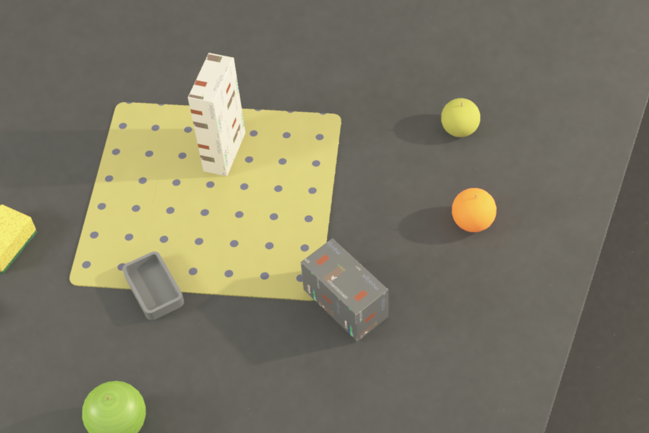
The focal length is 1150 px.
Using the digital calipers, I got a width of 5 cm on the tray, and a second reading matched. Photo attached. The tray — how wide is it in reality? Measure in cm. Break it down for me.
Real size: about 5.0 cm, as given
No estimate is needed, so the answer is 5.0 cm.
